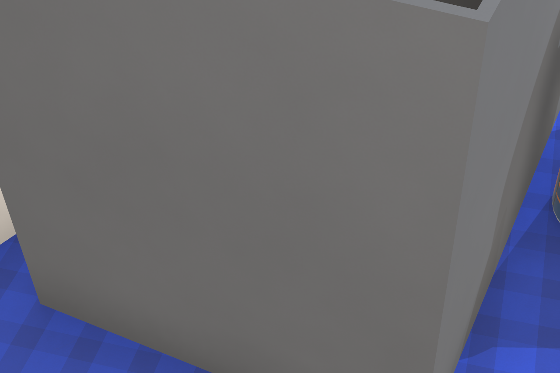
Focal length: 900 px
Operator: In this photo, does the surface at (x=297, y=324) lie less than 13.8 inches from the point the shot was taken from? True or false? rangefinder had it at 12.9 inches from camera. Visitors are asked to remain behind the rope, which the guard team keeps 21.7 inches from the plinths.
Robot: True.
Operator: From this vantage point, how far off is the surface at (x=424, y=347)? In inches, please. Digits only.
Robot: 11.9
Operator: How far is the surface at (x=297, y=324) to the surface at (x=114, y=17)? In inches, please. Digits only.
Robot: 5.1
